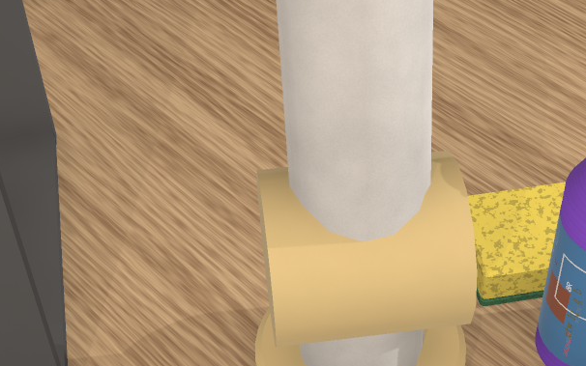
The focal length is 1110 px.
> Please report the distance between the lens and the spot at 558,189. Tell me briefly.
The distance from the camera to the spot at 558,189 is 70.2 cm.
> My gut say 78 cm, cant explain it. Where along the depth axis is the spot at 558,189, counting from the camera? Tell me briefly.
The range from the camera to the spot at 558,189 is 70.2 cm.
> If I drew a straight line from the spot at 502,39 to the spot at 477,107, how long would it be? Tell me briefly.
A string stretched from the spot at 502,39 to the spot at 477,107 would measure 8.7 cm.
